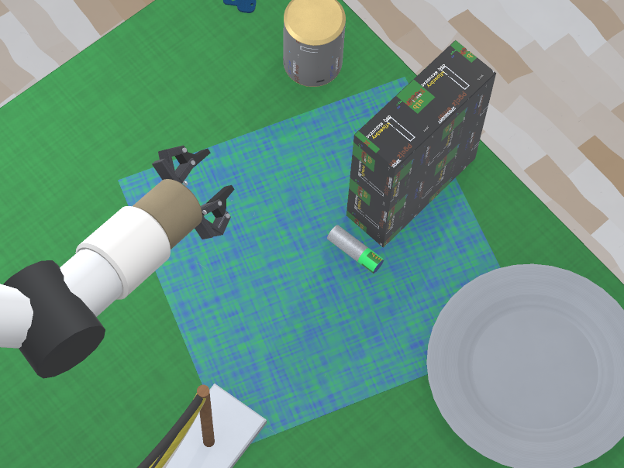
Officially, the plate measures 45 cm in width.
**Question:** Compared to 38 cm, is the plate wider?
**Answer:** Yes.

